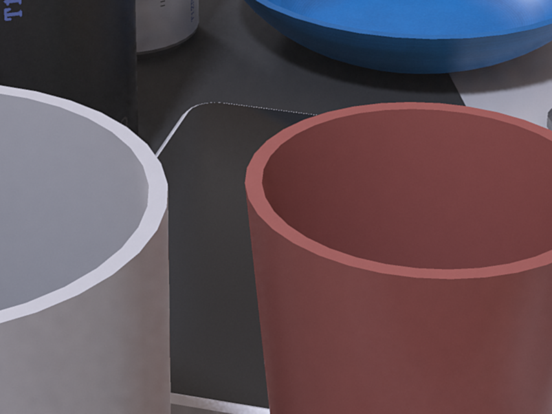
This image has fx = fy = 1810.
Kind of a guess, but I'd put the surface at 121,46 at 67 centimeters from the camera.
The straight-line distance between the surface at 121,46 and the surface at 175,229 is 5.7 centimeters.
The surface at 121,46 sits 49.8 centimeters from the camera.
